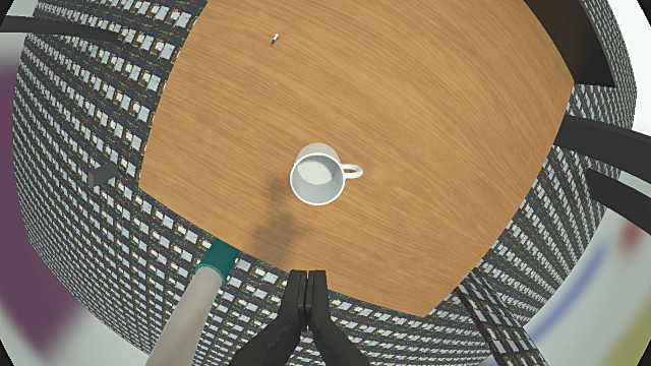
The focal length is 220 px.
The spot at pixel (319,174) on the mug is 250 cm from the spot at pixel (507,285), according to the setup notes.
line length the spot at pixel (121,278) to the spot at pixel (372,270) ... 250.7 cm.
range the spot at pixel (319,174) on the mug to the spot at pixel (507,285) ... 250 cm.
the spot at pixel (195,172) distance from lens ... 42.8 cm.
